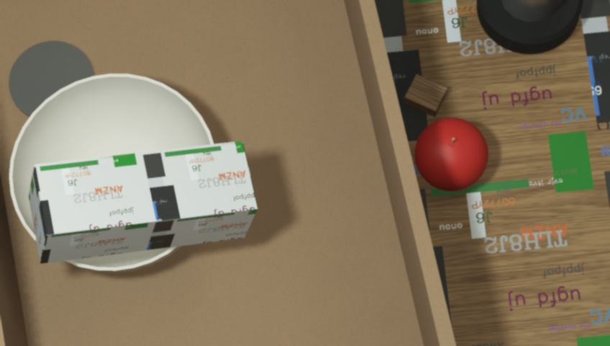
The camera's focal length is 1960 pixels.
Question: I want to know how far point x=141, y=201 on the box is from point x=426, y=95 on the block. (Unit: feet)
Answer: around 1.1 feet

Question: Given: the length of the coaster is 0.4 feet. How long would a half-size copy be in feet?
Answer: 0.2 feet

